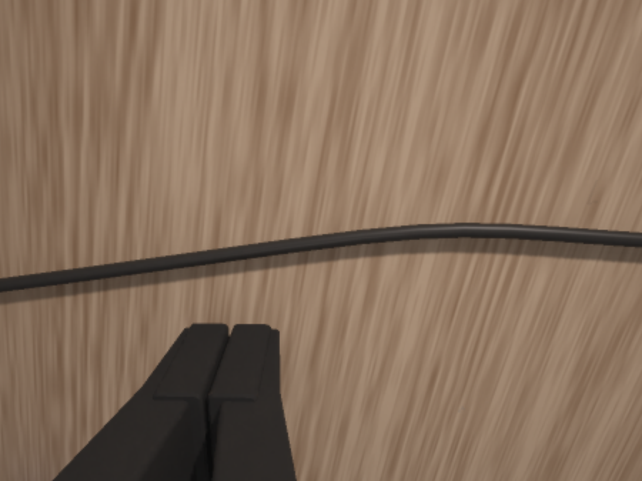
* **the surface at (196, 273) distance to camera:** 4.2 inches
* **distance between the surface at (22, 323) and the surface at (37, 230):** 1 inch
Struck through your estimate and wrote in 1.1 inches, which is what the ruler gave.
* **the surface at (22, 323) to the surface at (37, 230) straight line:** 1.1 inches
